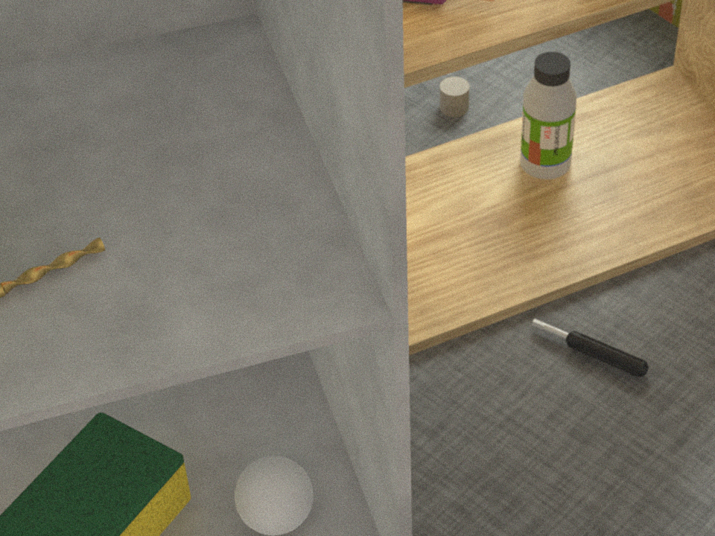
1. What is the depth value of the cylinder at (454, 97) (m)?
Roughly 1.411 meters.
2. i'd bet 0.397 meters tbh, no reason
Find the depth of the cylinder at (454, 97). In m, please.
I'd say 1.411 meters.
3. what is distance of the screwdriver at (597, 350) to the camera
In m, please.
Roughly 1.212 meters.
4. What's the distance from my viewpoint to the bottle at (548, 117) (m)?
1.299 meters or so.
